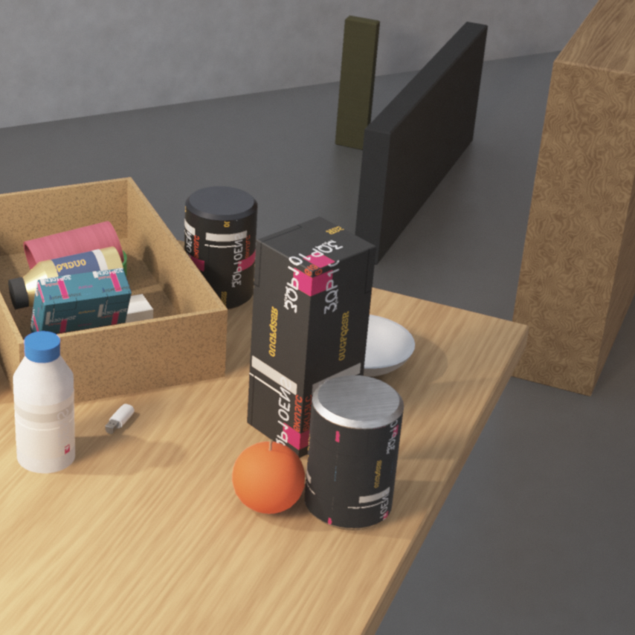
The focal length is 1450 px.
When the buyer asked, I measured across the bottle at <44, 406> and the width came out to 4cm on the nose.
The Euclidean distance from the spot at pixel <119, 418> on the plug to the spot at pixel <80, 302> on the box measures 9cm.
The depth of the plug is 105cm.
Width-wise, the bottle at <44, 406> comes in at 4cm.
